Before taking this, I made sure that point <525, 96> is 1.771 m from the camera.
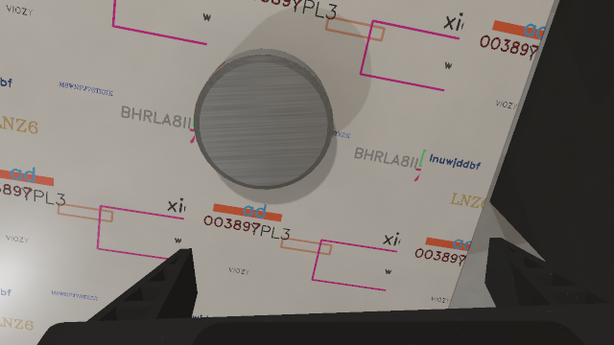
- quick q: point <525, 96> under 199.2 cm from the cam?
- yes
